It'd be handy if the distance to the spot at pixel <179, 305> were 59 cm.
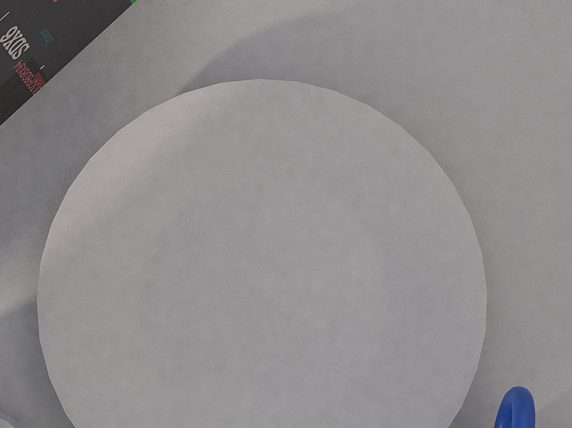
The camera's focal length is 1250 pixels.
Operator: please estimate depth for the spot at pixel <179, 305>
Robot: Relative to the camera, the spot at pixel <179, 305> sits at a depth of 61.3 cm.
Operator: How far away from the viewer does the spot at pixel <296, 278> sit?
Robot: In camera coordinates, the spot at pixel <296, 278> has a depth of 61.5 cm.
